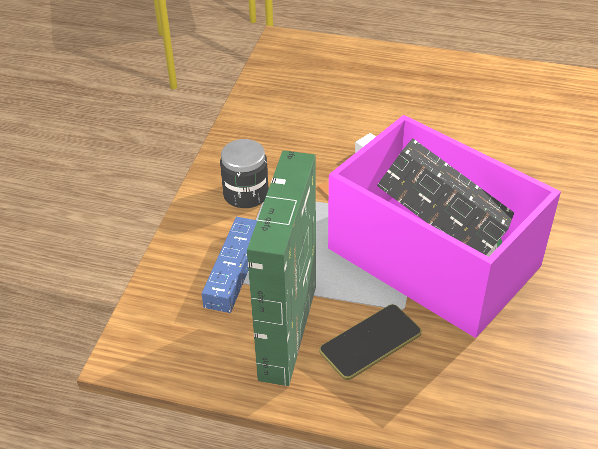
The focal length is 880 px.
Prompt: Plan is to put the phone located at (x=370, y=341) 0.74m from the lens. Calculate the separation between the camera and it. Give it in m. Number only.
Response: 1.357

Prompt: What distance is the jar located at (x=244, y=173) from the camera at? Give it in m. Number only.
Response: 1.523

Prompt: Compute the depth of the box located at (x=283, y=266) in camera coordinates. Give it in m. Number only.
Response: 1.124

